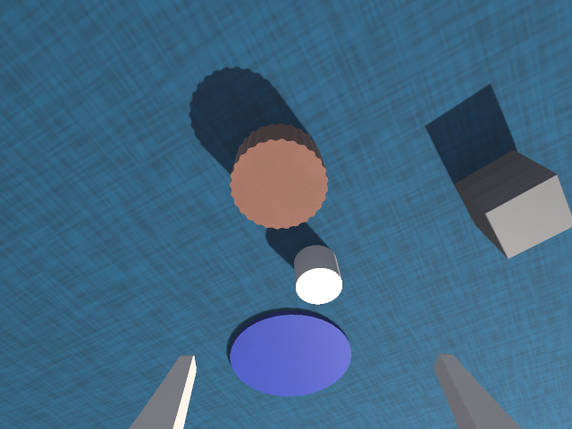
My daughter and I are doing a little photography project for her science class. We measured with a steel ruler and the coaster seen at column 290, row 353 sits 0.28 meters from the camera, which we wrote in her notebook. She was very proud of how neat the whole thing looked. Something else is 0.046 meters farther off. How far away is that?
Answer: 0.326 meters.
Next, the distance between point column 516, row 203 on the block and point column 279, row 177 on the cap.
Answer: Approx. 0.123 meters.
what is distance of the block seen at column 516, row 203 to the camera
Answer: Approx. 0.18 meters.
